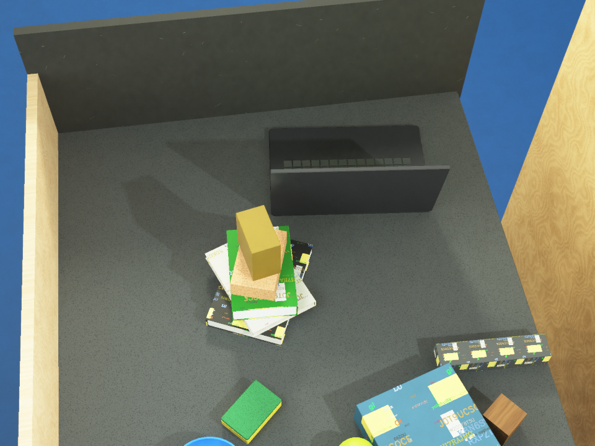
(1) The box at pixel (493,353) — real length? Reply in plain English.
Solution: 0.21 meters end to end.
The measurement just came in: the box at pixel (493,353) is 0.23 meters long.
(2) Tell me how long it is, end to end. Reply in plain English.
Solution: It's 0.23 meters, as stated.
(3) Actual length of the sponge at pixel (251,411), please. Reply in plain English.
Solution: It's 0.11 meters long.
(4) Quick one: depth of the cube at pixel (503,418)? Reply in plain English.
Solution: It's 1.63 meters away.
